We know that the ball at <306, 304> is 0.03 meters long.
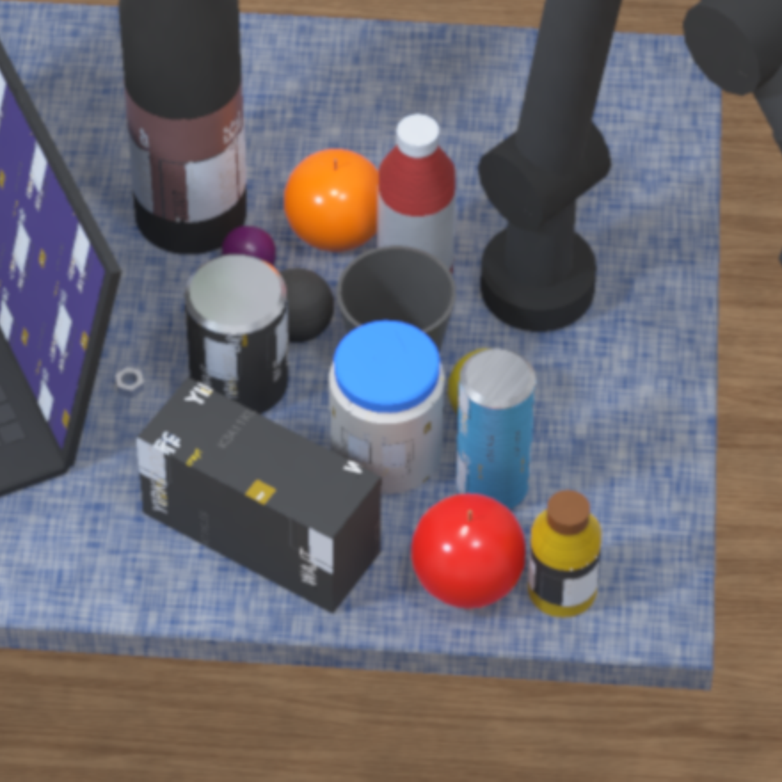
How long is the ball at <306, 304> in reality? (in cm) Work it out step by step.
Actual size = 3.0 cm, as given
So the length is 3.0 cm.
